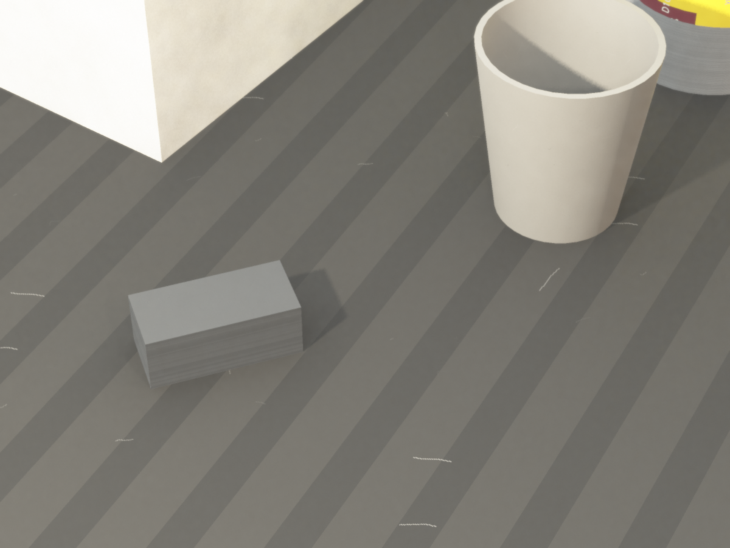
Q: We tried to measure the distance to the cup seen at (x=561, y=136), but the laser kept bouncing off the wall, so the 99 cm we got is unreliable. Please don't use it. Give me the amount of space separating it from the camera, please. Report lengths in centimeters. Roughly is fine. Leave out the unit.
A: 73
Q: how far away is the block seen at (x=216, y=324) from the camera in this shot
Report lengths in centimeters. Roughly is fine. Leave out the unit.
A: 71
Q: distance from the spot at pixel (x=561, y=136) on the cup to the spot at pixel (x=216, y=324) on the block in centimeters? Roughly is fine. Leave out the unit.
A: 16
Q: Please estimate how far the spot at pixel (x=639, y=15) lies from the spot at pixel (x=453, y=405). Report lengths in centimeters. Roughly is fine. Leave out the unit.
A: 19
